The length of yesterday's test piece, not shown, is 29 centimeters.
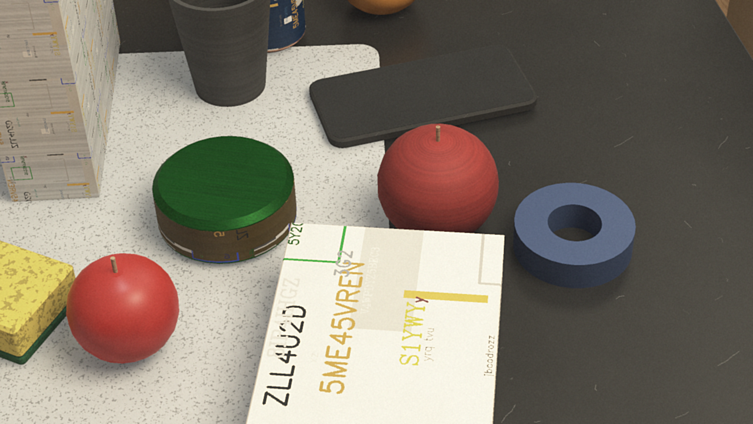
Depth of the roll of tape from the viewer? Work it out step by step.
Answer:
Real span ≈ 7.0 cm
Endpoints: (513, 232), (634, 239)
Apparent span = √((634 − 513)² + (239 − 232)²) = 121 px
Focal length ≈ 1420 px
Distance from the camera = focal length × real span / apparent span = 1420 × 7.0 / 121 = 82.1 cm
